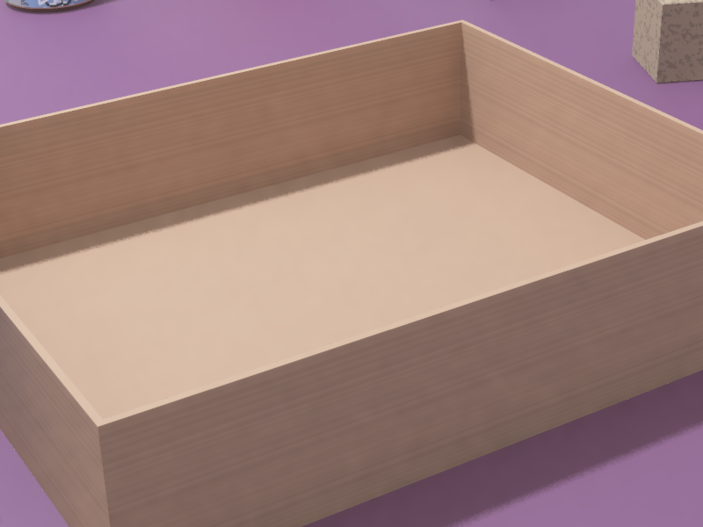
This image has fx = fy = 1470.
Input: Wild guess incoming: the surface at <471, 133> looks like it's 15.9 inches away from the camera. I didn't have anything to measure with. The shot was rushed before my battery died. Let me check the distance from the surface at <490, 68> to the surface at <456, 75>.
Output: 1.1 inches
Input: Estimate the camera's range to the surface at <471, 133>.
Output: 30 inches or so.
